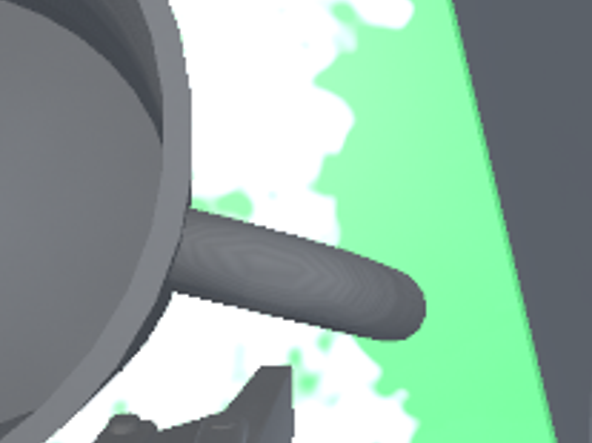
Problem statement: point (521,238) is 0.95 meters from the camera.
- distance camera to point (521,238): 0.95 meters
